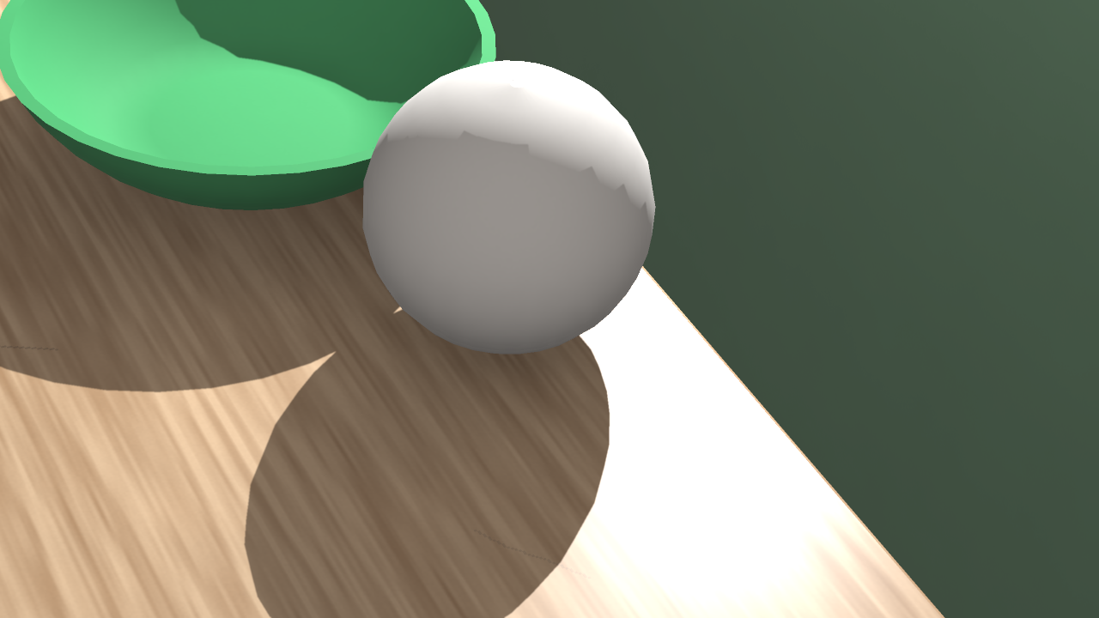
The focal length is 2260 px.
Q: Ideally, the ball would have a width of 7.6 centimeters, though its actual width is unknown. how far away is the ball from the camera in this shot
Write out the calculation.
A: Physical size ~ 5.5 cm
Endpoints: (363, 207), (654, 207)
Size in the image = 654 - 363 = 291 px
Distance = focal length * physical size / size in the image = 2260 * 5.5 / 291 = 42.7 cm
